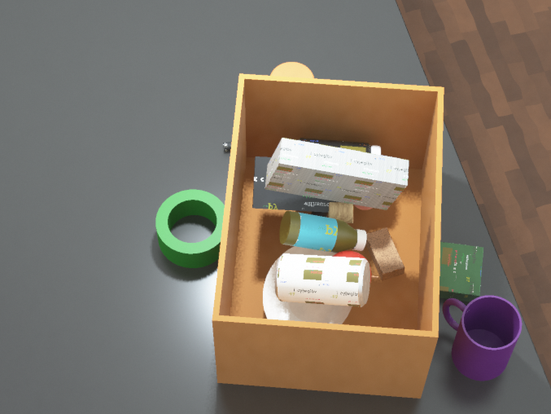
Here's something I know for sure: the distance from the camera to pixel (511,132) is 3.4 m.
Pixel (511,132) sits 3.4 m from the camera.
